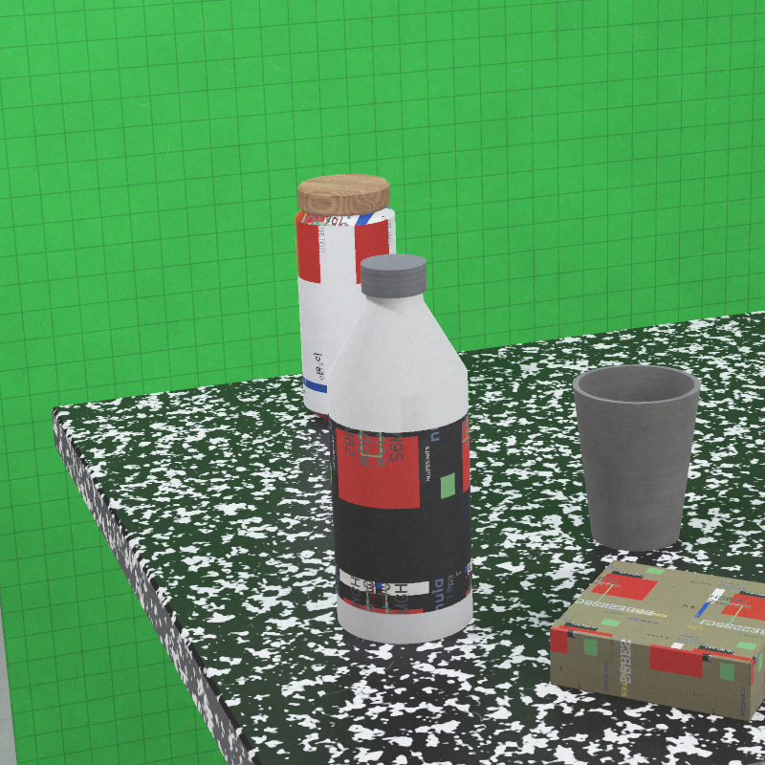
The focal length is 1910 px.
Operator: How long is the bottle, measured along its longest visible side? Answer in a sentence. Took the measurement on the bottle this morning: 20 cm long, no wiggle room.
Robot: The true length of the bottle, not its pixel size, is 20 cm.
